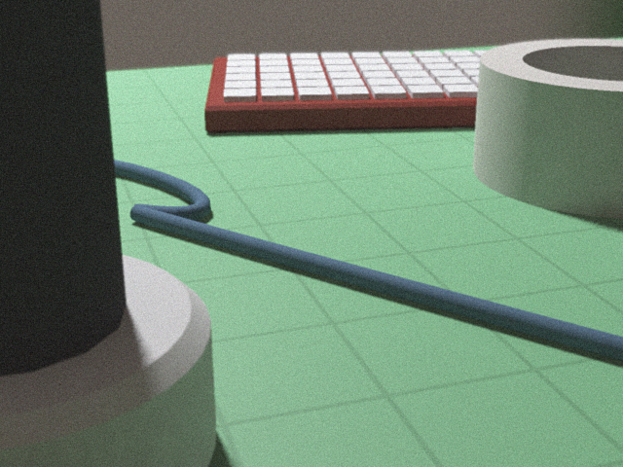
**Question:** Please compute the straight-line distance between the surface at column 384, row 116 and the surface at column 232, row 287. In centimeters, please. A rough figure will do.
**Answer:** 20 cm.

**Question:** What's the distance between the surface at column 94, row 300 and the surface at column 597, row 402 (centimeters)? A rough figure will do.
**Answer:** 13 cm.

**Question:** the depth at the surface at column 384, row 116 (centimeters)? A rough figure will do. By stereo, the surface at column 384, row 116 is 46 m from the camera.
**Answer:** I think there's been a mix-up: it looks like 46 cm, not 46 m.

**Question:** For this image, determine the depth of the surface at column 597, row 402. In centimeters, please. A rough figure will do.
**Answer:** 23 cm.

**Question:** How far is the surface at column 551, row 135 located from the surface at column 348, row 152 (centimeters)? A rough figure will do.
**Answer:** 11 cm.

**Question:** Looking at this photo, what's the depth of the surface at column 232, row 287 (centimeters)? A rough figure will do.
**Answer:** 29 cm.

